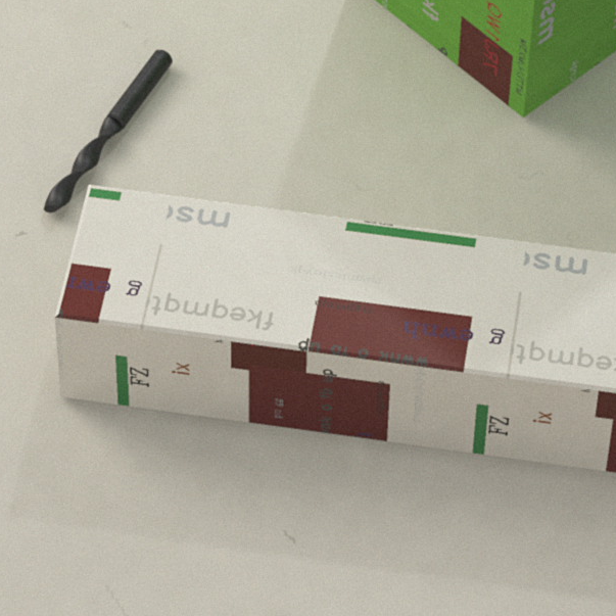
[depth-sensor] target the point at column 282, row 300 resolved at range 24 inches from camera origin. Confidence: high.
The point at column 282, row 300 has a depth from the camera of 24 inches.
